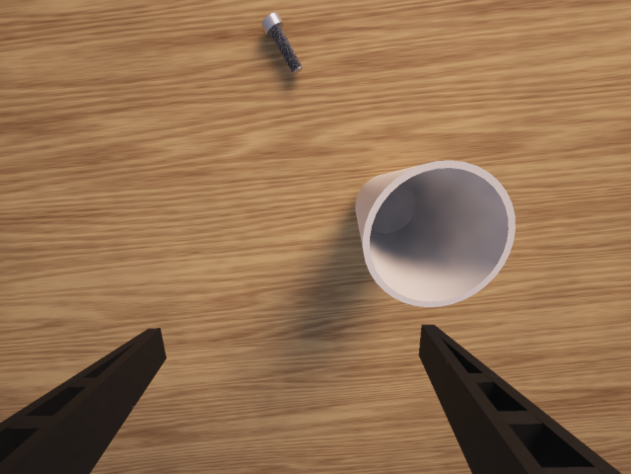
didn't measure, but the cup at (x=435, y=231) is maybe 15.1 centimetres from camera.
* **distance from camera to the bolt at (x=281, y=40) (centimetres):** 17.2
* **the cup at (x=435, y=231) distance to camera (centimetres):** 17.7
